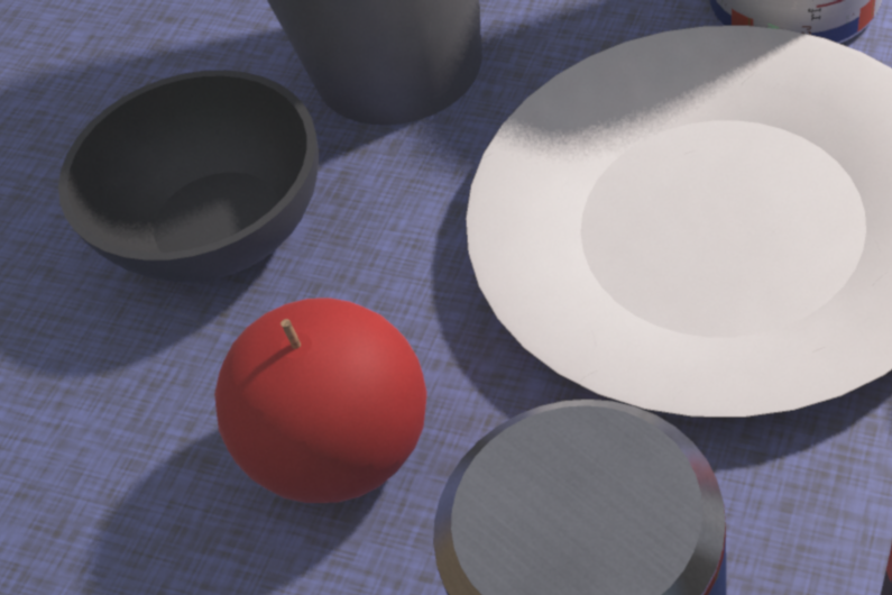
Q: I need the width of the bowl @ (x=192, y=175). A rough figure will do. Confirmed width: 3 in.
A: 3 in
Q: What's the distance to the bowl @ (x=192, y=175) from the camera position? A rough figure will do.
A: 16 in
